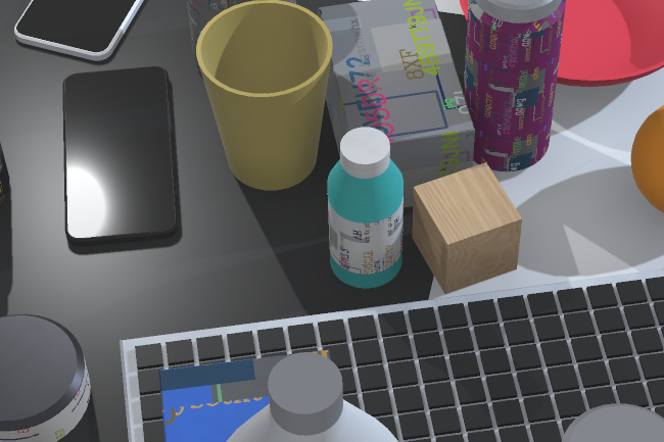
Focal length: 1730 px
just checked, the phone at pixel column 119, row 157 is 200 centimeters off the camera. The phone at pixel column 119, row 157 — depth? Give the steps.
Depth ≈ 200.0 cm, as given
No estimate is needed, so the answer is 200.0 cm.
